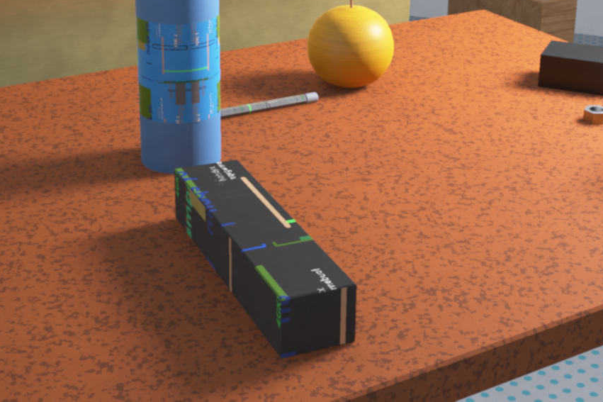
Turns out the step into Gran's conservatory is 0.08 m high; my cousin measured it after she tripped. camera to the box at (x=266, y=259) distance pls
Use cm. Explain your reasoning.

Real span ≈ 5.6 cm
Opposite edges: (226, 284), (301, 227)
Span in the image = sqrt((301 - 226)^2 + (284 - 227)^2) = 94 px
Focal length ≈ 1200 px
Depth = focal length * real span / span in the image = 1200 * 5.6 / 94 = 71.5 cm
